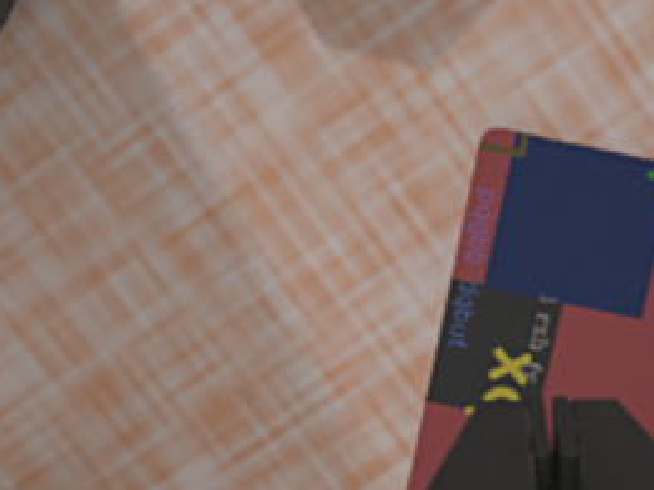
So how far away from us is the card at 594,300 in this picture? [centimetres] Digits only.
22.4
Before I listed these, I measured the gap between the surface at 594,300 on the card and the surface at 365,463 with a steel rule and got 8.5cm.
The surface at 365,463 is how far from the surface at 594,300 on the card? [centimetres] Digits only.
8.5
